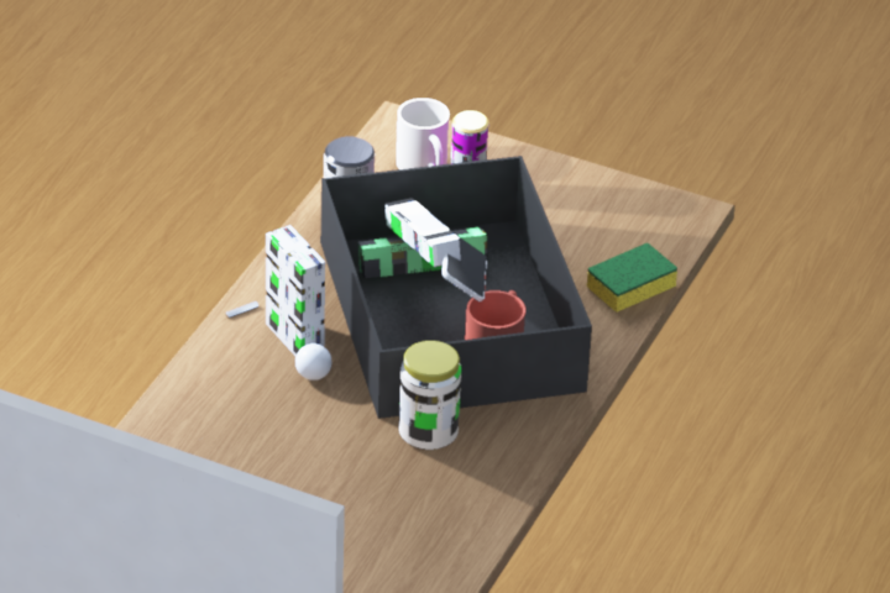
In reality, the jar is 0.08 m wide.
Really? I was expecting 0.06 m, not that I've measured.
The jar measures 0.08 m across.
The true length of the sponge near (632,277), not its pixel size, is 0.12 m.
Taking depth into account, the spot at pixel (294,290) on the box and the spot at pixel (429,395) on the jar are 0.28 m apart.
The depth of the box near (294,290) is 4.82 m.
